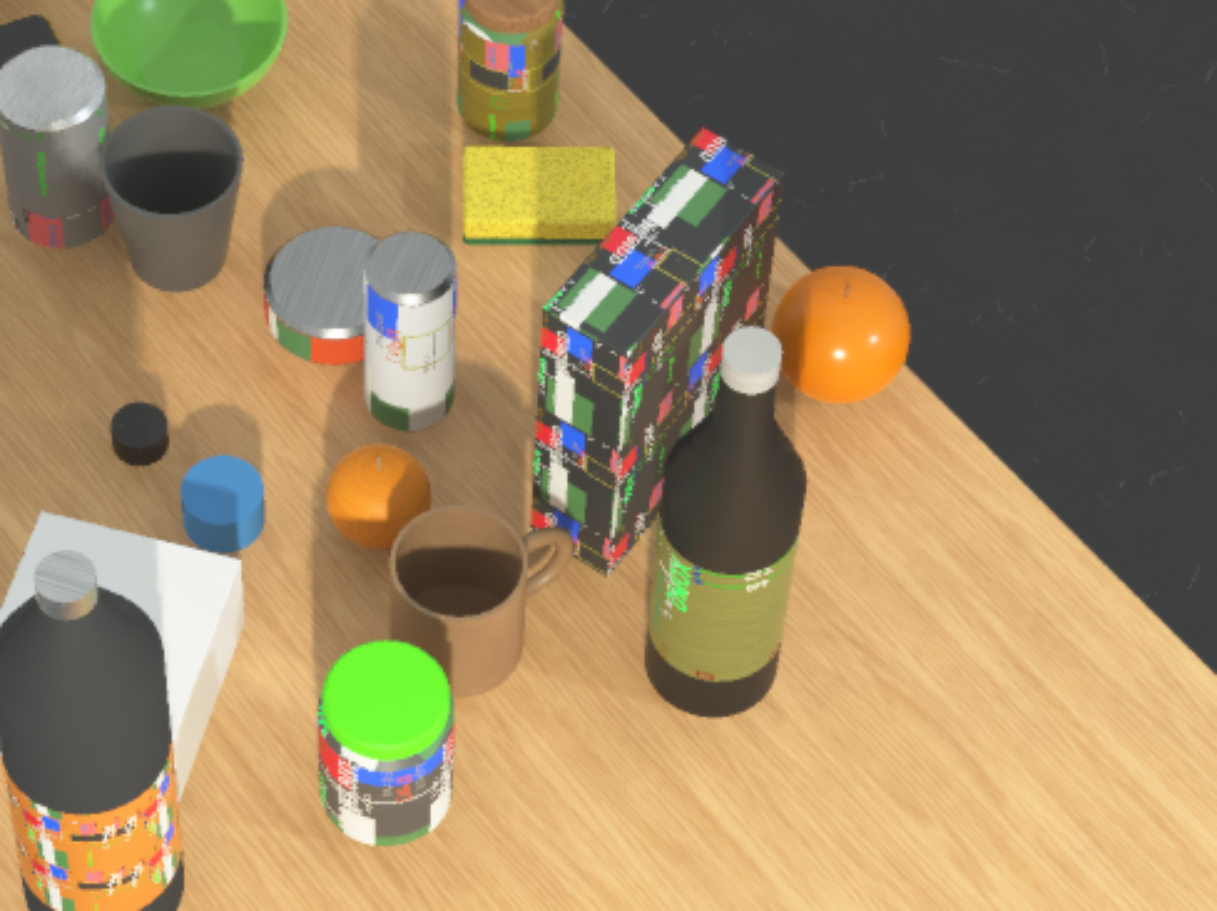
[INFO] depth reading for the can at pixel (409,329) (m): 2.16
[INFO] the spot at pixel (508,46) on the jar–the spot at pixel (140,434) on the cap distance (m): 0.33
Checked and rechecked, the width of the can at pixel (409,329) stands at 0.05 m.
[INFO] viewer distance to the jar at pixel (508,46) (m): 2.23
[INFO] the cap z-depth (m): 2.16
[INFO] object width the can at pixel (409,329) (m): 0.05
